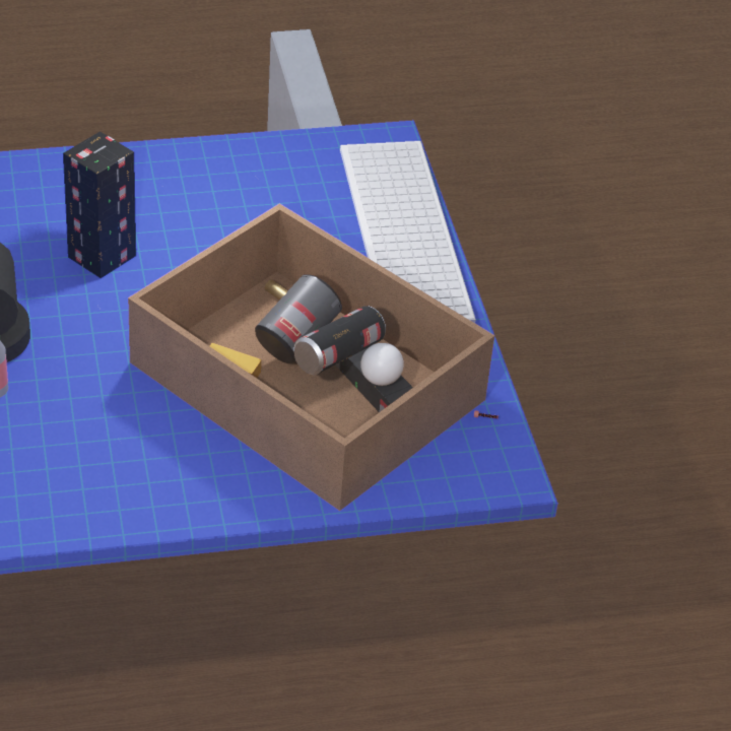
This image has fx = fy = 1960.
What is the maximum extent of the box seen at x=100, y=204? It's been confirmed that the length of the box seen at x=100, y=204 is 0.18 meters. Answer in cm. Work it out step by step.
Real span = 18.0 cm (your figure)
So the length is 18.0 cm.
